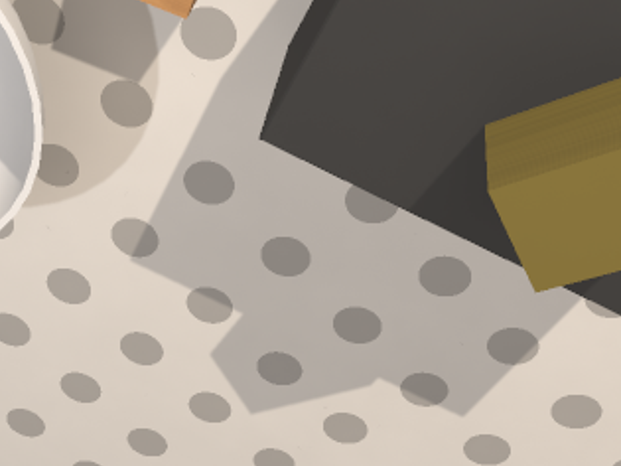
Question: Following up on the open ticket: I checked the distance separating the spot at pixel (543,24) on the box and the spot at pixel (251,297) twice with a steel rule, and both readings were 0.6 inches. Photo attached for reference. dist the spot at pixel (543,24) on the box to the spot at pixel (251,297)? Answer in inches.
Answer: About 8.3 inches, going by the photo. Is 0.6 inches a typo?

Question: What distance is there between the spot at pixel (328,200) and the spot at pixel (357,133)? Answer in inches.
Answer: about 4.1 inches

